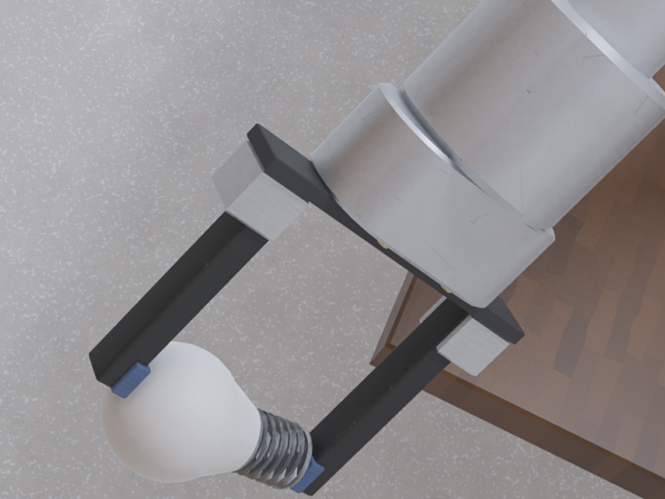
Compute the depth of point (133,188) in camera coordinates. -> Approximately 161.5 cm.
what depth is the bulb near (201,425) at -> It's about 58.4 cm away.
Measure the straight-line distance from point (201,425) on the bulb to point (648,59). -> Just about 19.4 cm.
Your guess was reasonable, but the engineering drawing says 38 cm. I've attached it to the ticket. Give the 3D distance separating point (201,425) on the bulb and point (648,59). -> I'll go with the given 38 cm.
